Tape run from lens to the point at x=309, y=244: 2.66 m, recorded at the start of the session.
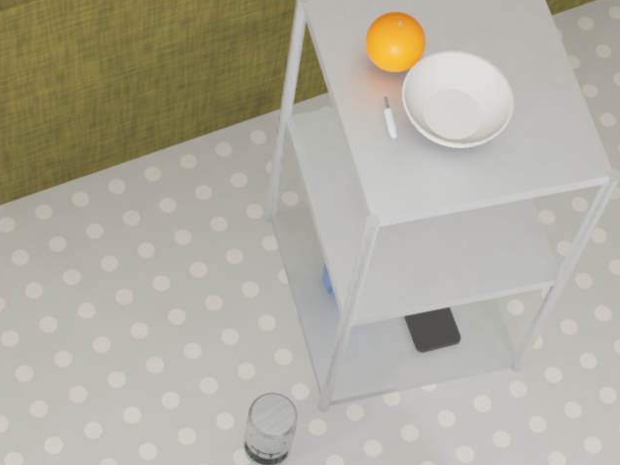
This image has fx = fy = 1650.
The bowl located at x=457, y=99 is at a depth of 2.11 m.
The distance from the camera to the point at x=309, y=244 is 2.66 m.
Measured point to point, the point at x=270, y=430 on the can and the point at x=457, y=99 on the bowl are 0.59 m apart.
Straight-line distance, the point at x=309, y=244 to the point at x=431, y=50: 0.6 m.
